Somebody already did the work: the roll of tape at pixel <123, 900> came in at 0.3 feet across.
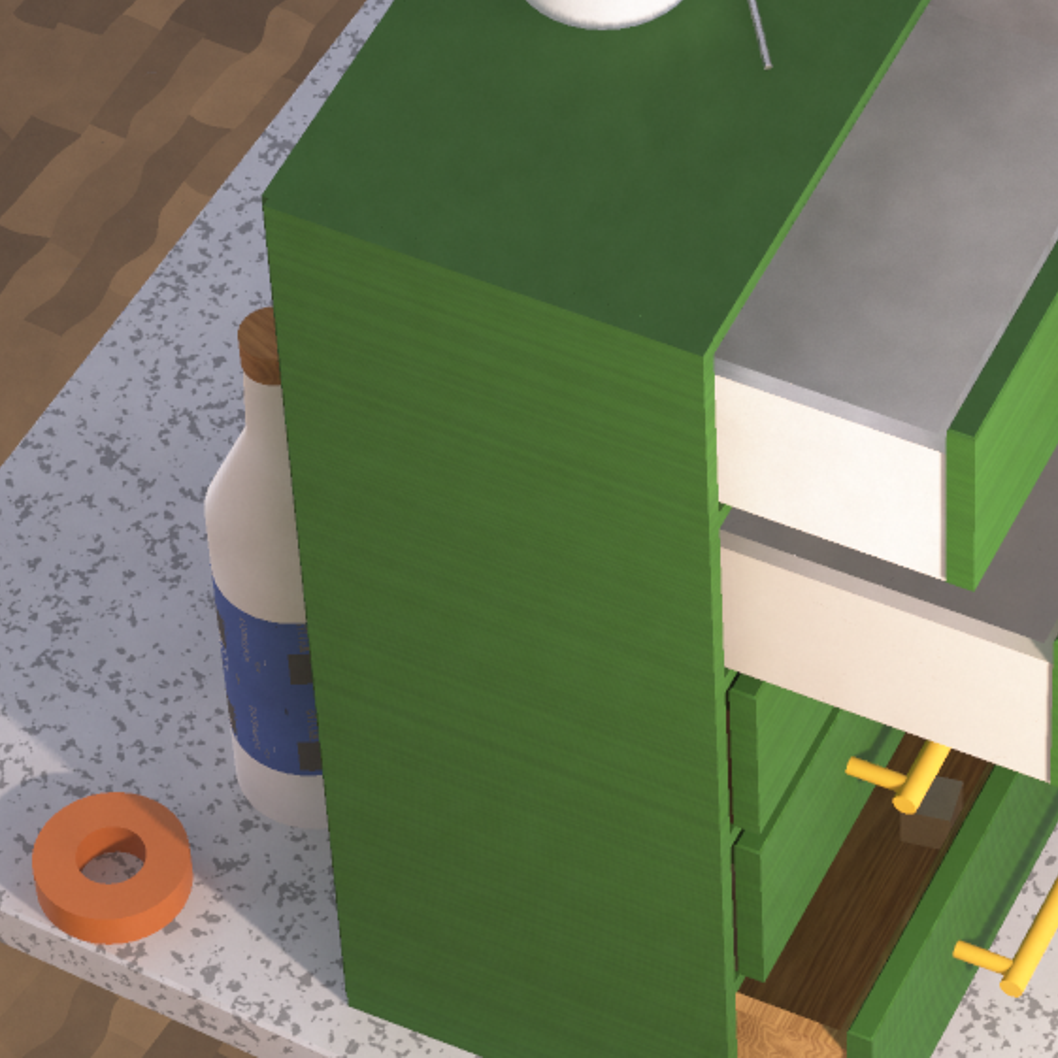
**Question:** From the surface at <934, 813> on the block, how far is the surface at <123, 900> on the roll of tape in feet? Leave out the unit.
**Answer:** 1.5

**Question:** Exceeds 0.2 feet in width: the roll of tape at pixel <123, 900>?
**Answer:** Yes.

